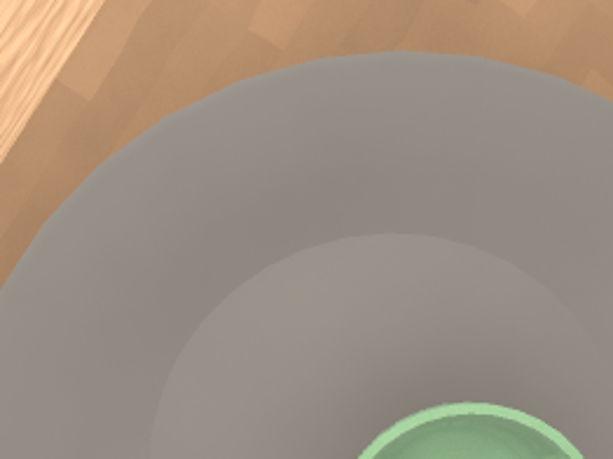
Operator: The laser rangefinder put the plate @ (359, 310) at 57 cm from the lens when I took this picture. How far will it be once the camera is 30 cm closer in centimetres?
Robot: 27 cm
